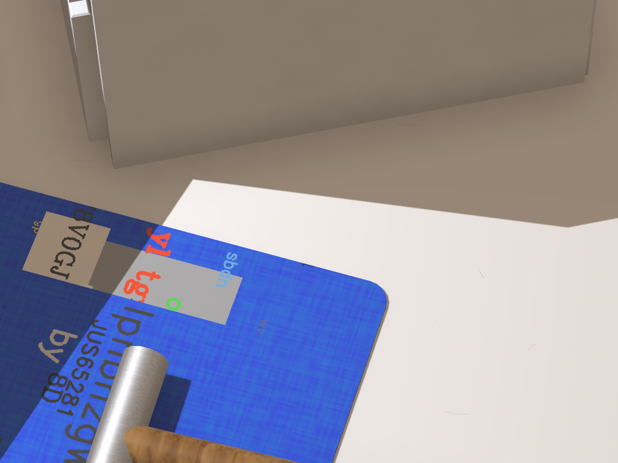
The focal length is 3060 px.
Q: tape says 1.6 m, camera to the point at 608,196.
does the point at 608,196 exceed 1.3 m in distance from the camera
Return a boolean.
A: True
